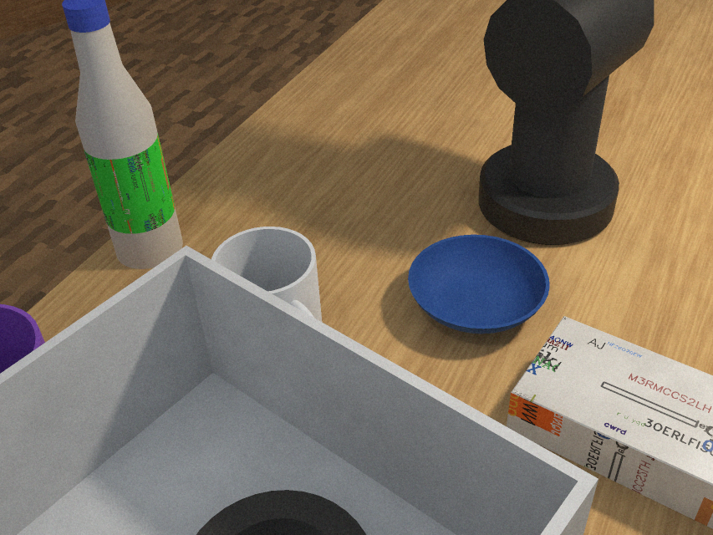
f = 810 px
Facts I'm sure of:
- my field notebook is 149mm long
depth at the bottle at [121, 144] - 631mm
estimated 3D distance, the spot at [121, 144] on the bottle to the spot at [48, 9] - 2393mm
